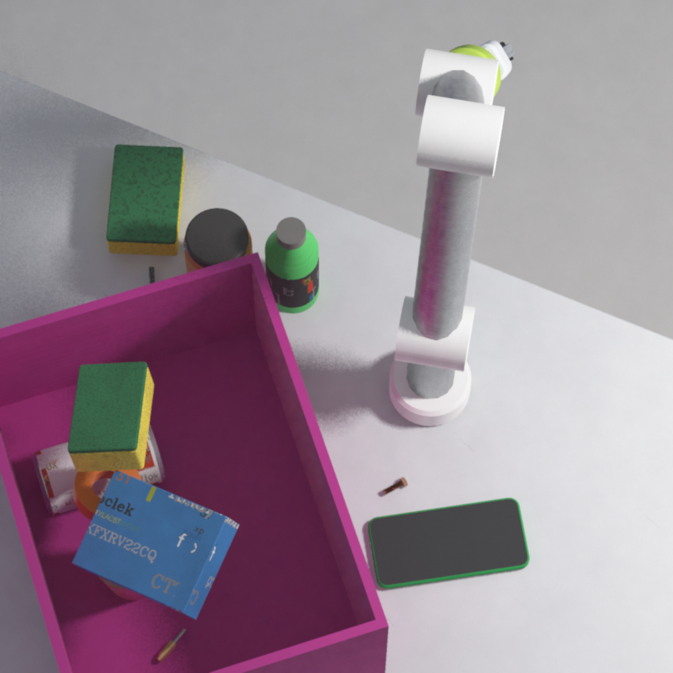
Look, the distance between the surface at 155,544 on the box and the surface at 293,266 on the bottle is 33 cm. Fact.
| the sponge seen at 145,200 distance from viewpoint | 259 cm. |
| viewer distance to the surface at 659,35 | 351 cm. |
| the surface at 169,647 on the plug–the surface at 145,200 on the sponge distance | 47 cm. |
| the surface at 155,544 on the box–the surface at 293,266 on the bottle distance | 33 cm. |
